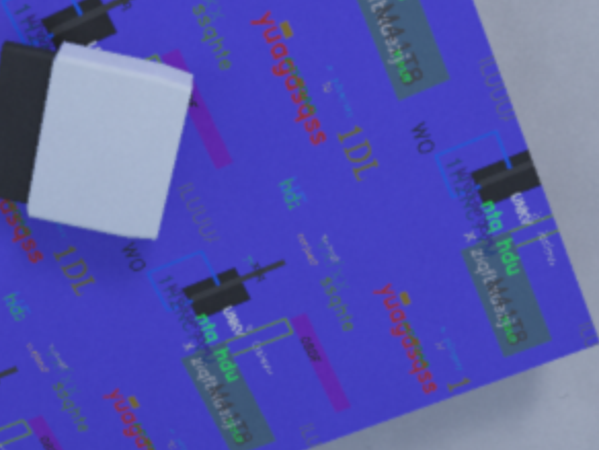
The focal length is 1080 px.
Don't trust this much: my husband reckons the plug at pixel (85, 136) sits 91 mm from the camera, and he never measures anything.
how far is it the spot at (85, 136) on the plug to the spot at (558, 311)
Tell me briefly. Roughly 107 mm in a straight line.
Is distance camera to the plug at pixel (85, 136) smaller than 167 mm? no
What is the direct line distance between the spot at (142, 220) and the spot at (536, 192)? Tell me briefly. I get 80 mm.
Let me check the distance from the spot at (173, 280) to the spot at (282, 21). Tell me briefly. Straight line: 60 mm.
